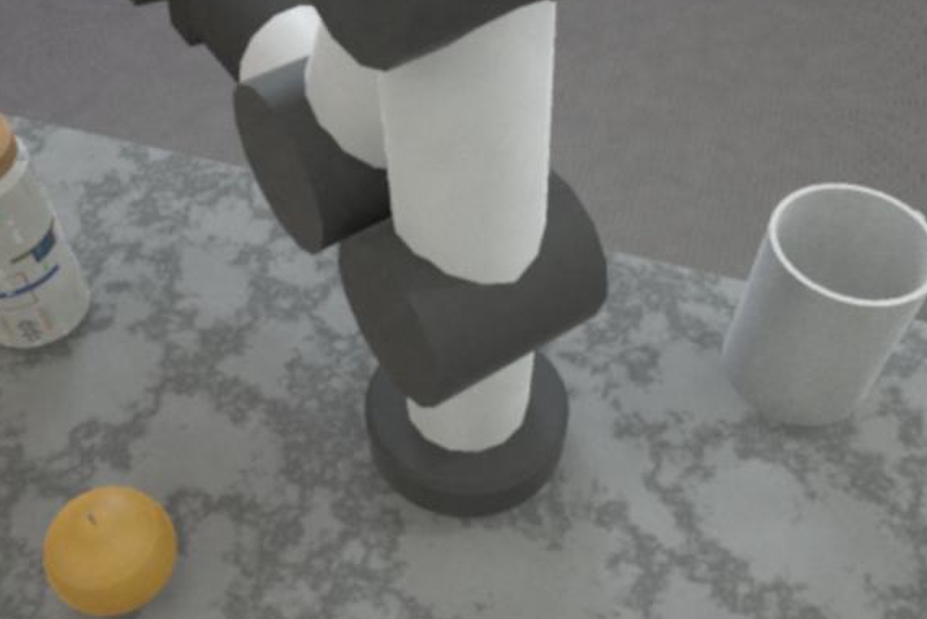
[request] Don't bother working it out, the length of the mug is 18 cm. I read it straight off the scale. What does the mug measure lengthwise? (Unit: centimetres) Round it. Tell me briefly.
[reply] 18 cm end to end.
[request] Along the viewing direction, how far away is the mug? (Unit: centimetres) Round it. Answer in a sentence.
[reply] That's 65 cm.
